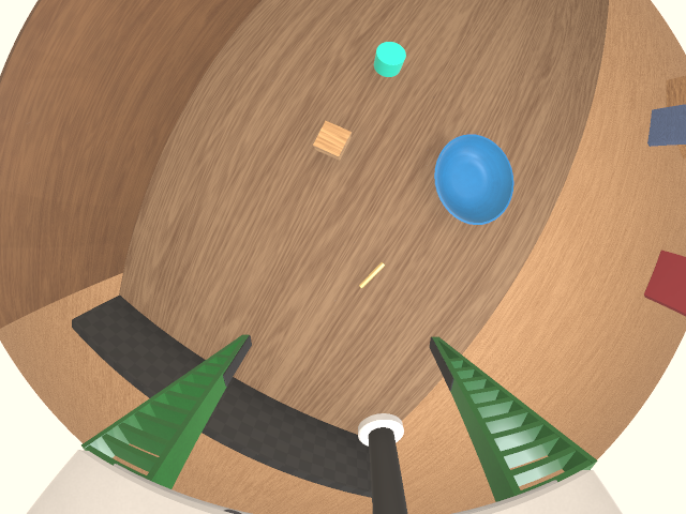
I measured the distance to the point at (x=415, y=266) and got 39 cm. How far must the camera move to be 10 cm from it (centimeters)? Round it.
That comes to 29 cm.
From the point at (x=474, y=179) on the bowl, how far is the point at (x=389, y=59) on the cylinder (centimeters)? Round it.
I get 21 cm.
